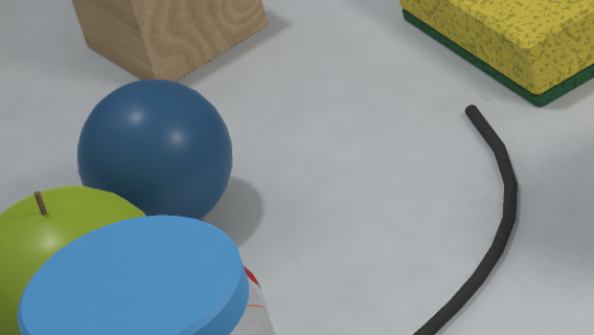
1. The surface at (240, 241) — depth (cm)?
125.7 cm.
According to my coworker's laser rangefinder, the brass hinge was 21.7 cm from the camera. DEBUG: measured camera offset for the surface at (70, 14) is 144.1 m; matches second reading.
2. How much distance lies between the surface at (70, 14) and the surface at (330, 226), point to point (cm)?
24.9 cm.
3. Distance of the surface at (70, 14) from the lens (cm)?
Roughly 144.1 cm. The 144.1 m figure must have the wrong number or unit.
